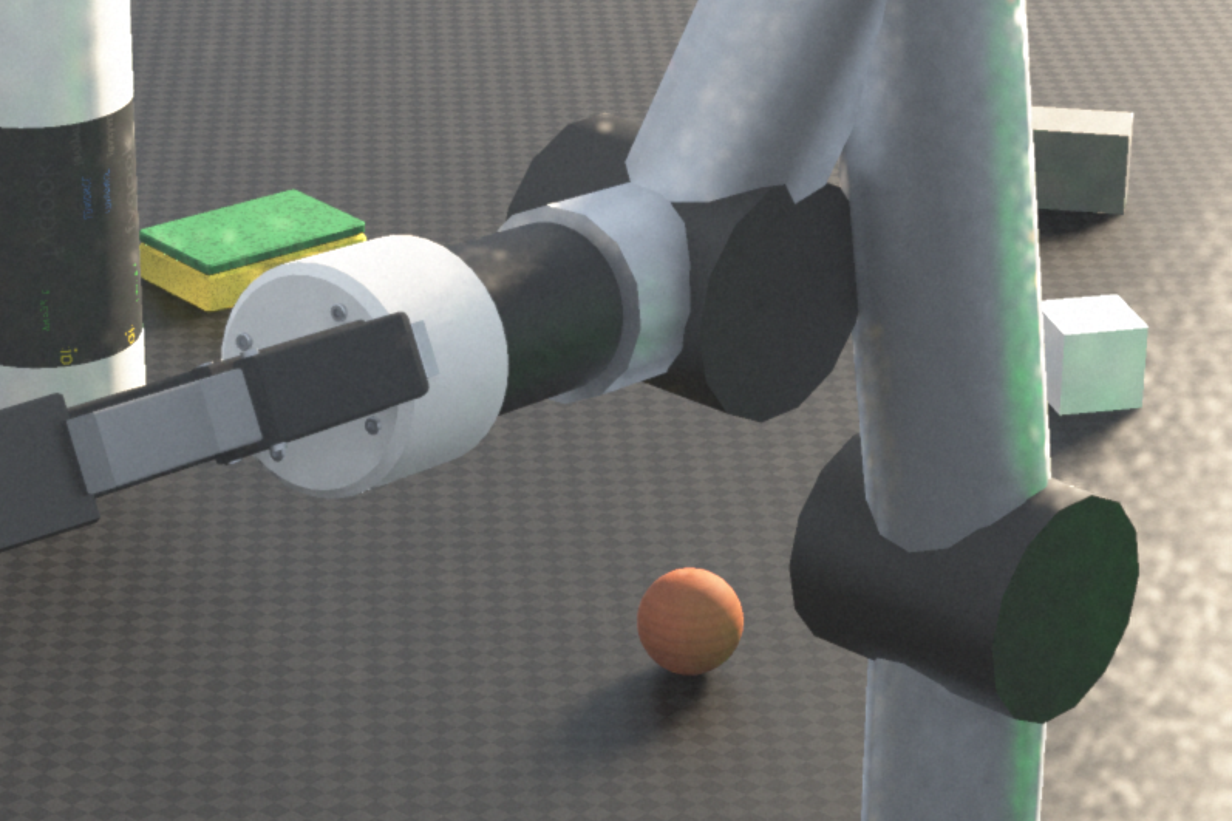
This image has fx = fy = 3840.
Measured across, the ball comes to 4.2 cm.
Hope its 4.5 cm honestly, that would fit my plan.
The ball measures 4.2 cm across.
